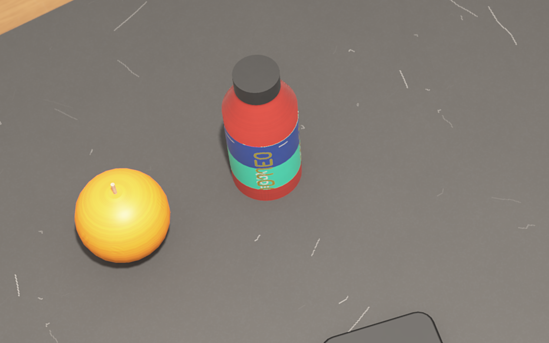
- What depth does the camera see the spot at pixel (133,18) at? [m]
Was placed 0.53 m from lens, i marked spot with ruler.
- Based on your figure, 0.53 m.
